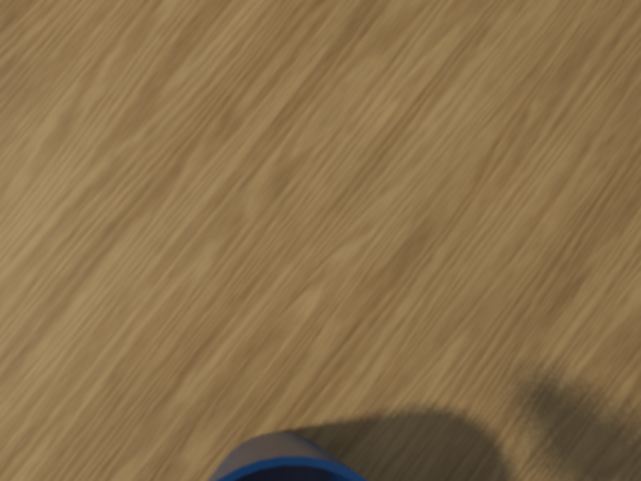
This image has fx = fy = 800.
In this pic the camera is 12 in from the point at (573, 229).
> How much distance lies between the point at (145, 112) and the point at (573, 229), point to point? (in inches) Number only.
7
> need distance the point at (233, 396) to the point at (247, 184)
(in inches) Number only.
3
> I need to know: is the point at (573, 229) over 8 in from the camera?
Yes.
